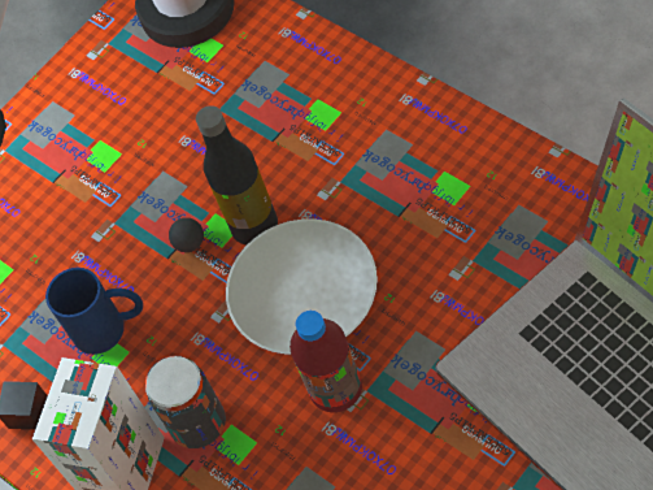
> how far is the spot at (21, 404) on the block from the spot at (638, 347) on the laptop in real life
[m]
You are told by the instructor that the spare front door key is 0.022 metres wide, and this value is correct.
0.7 metres.
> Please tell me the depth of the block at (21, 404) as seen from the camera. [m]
1.8 metres.
